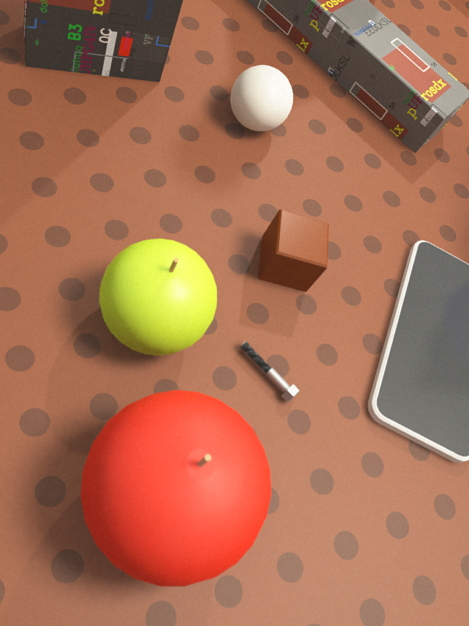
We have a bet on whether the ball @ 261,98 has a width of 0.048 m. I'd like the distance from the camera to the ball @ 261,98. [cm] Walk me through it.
Physical span ≈ 4.2 cm
Endpoints: (238, 121), (284, 75)
Apparent span = √((284 − 238)² + (121 − 75)²) = 65 px
Focal length ≈ 630 px
Distance = focal length × physical span / apparent span = 630 × 4.2 / 65 = 40.7 cm
